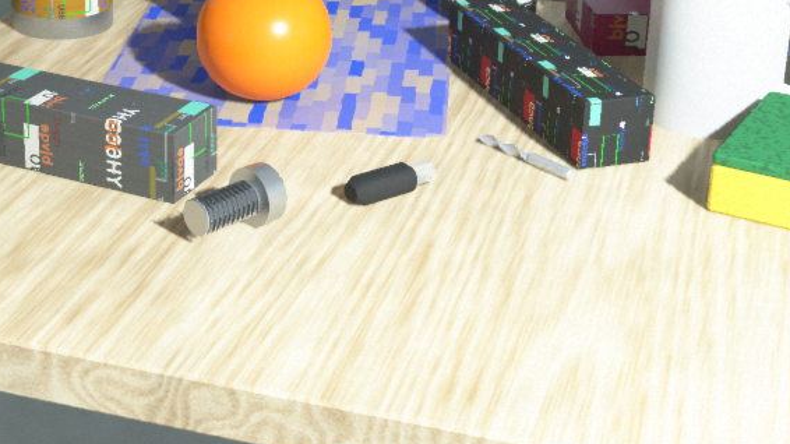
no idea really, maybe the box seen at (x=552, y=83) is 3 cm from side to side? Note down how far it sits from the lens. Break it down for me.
Real size ≈ 5.7 cm
Endpoints: (522, 121), (575, 42)
Size in pixels = √((575 - 522)² + (121 - 42)²) = 95 px
Focal length ≈ 1630 px
Distance from the camera = focal length × real size / size in pixels = 1630 × 5.7 / 95 = 97.8 cm
